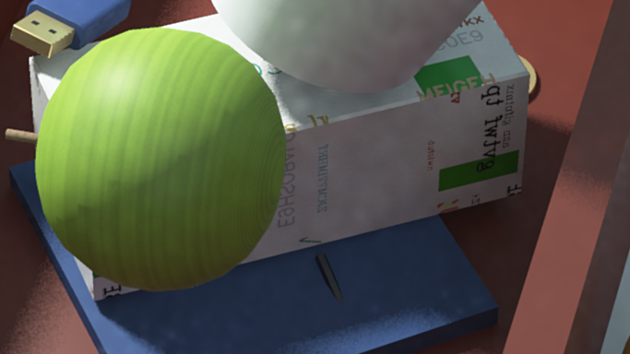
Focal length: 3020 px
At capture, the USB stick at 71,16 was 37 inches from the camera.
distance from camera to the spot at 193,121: 32.7 inches.
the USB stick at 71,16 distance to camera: 37 inches.
